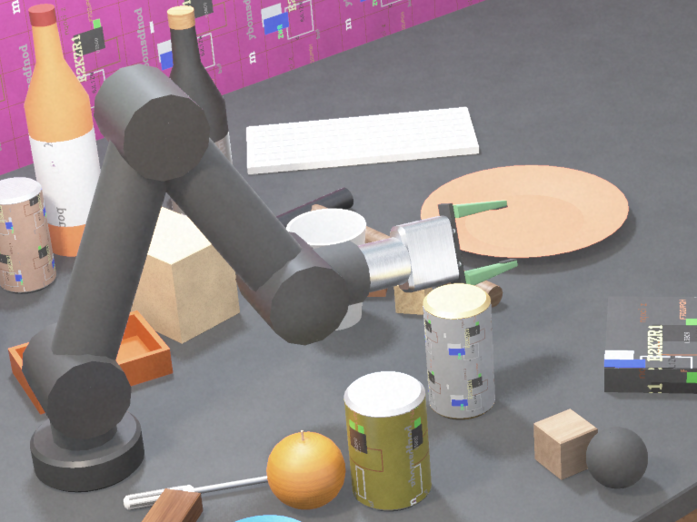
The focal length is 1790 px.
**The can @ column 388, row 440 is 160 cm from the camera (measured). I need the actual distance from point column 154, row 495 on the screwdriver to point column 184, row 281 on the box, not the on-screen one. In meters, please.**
Around 0.32 metres.

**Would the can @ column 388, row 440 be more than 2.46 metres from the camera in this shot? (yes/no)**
No.

